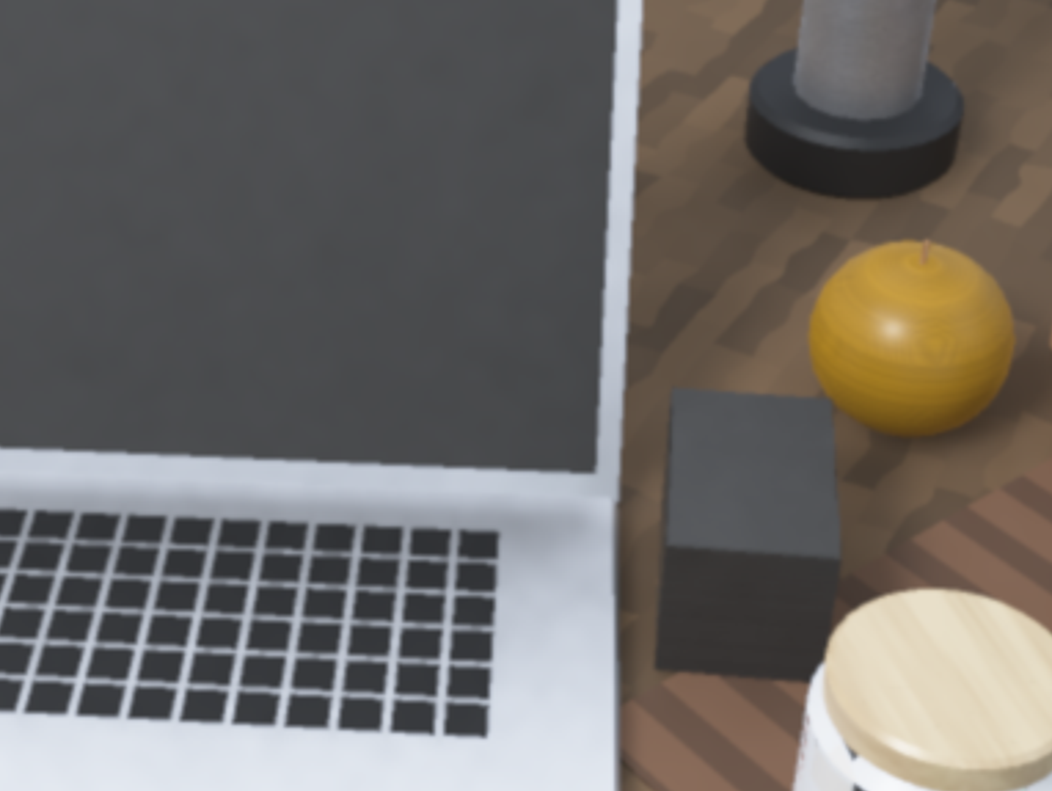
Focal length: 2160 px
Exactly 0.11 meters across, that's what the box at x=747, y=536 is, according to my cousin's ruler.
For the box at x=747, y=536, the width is 0.11 meters.
